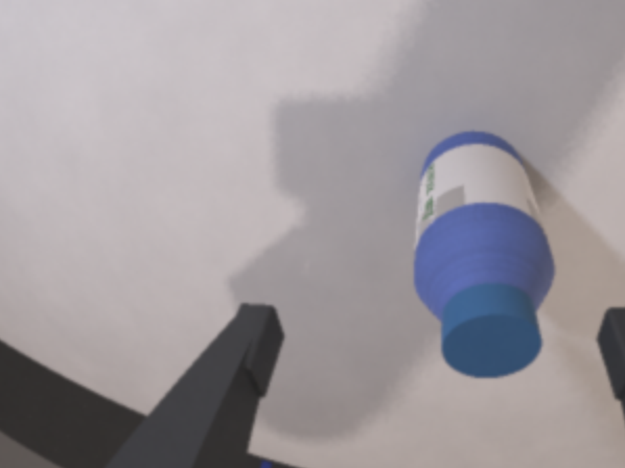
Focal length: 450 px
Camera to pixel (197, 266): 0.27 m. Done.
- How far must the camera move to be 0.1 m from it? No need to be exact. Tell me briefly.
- That comes to 0.17 m.
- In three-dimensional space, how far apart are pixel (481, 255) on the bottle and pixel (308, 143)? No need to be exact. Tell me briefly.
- I get 0.11 m.
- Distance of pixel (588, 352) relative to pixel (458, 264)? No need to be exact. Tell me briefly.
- I get 0.19 m.
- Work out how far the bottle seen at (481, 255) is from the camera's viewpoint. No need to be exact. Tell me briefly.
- 0.12 m.
